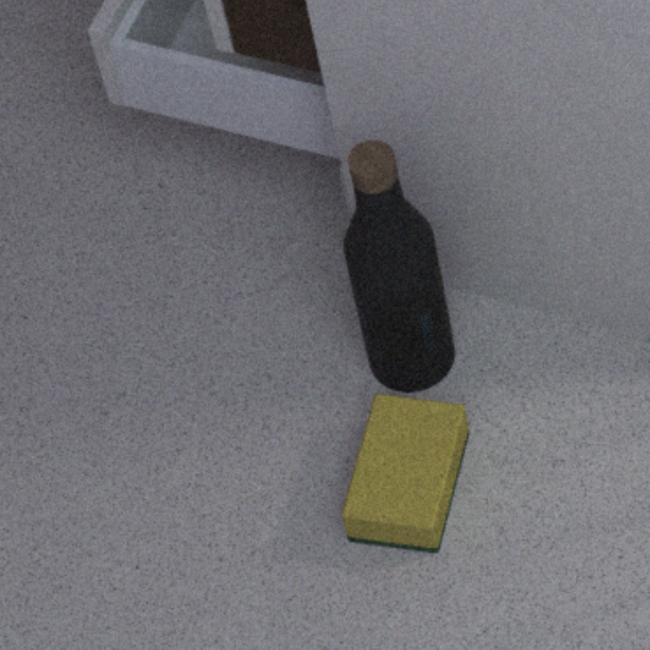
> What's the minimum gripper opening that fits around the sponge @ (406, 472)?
0.07 m.
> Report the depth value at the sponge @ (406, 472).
2.1 m.
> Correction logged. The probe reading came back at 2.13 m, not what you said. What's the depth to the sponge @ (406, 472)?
2.13 m.
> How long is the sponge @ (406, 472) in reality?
0.1 m.
